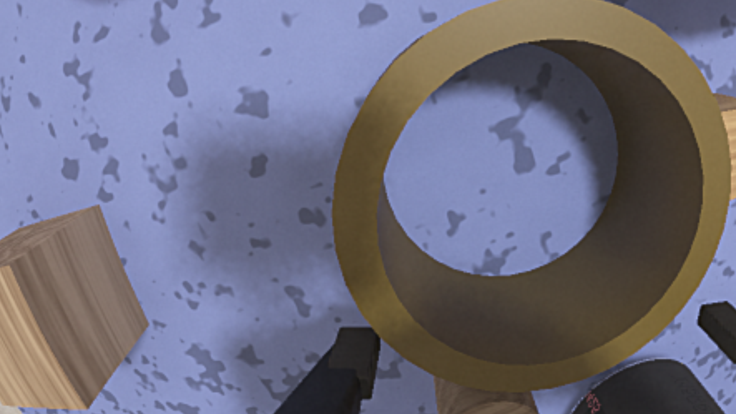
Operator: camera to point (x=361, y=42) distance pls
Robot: I'd estimate 126 mm.
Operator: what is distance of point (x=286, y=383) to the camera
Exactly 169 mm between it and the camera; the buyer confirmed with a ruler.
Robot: No need to estimate: it's 169 mm.
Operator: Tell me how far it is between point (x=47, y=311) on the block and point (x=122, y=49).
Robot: It comes to 84 mm.
